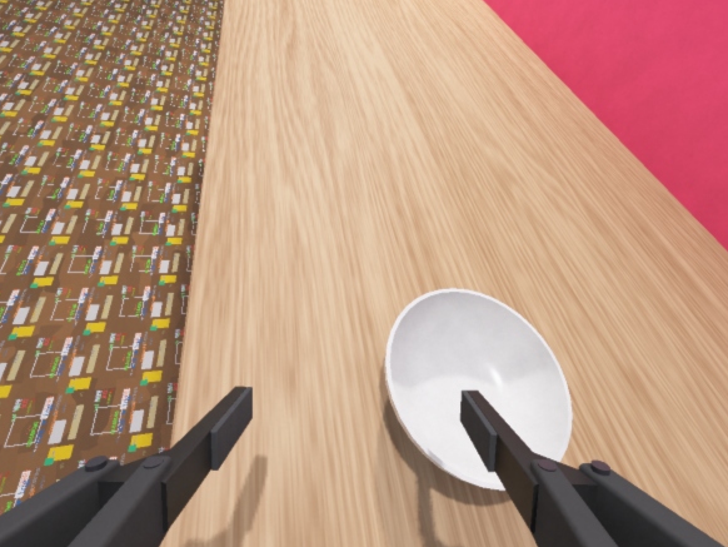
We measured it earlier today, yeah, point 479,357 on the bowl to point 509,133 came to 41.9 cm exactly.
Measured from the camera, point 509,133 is 52.4 cm away.
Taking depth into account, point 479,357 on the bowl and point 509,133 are 41.9 cm apart.
